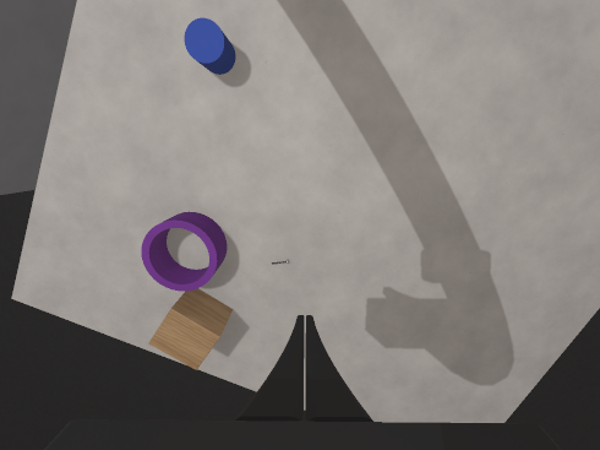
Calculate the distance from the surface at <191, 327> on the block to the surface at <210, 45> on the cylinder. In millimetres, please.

327 mm.

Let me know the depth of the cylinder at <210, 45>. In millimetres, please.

309 mm.

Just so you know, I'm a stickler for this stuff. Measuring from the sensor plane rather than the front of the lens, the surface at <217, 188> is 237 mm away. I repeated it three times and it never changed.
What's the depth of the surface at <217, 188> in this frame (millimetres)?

237 mm.

